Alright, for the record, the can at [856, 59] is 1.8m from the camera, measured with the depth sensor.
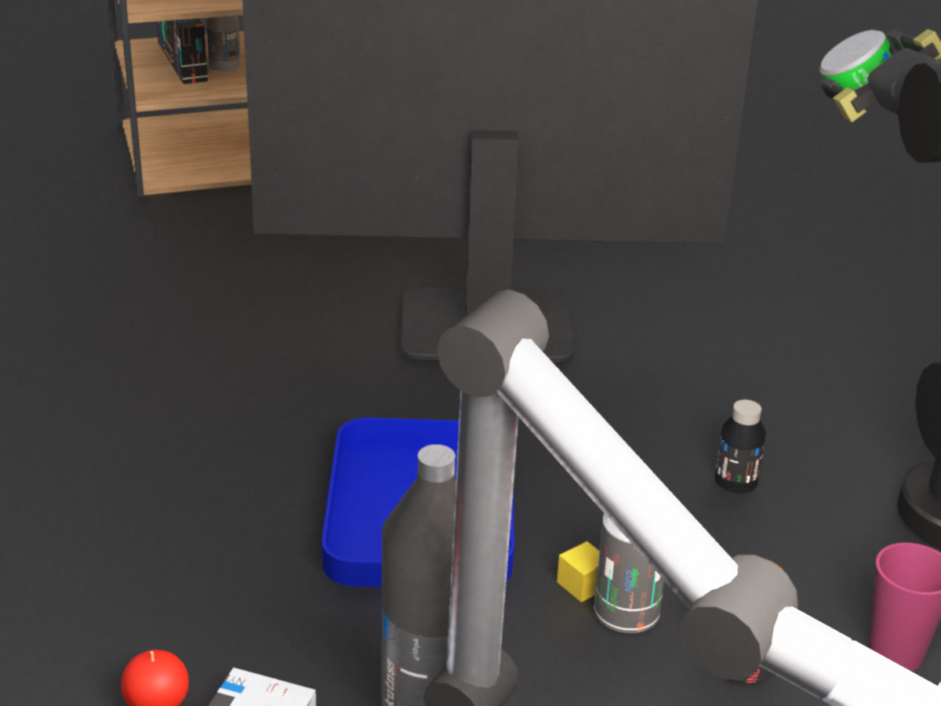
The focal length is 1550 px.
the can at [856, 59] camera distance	1.8m
